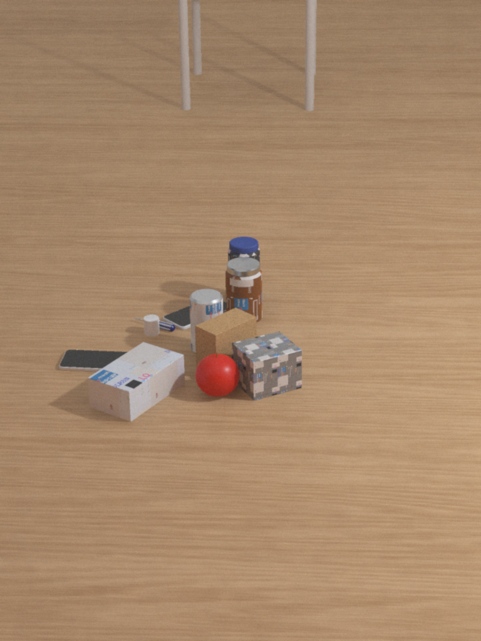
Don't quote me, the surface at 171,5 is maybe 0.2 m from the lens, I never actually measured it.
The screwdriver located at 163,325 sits 2.77 m from the camera.
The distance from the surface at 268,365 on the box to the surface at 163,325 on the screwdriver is 0.36 m.
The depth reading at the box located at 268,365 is 2.49 m.
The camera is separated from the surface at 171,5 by 5.3 m.
